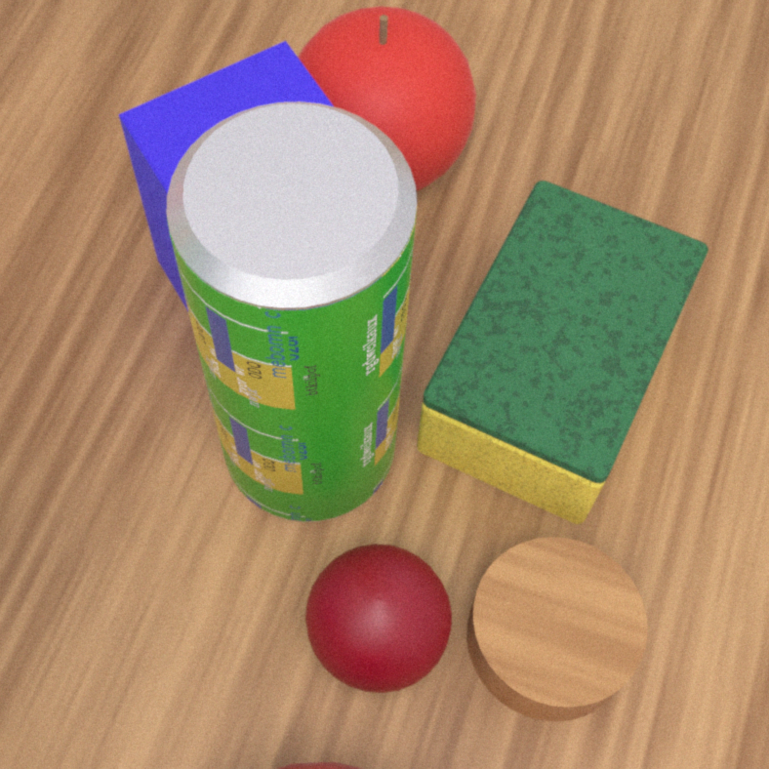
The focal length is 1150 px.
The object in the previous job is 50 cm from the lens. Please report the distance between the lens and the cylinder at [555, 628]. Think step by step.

Real size ~ 5.0 cm
Opposite edges: (490, 692), (618, 564)
Size in pixels = sqrt((618 - 490)**2 + (692 - 564)**2) = 181 px
Distance = focal length * real size / size in pixels = 1150 * 5.0 / 181 = 31.8 cm
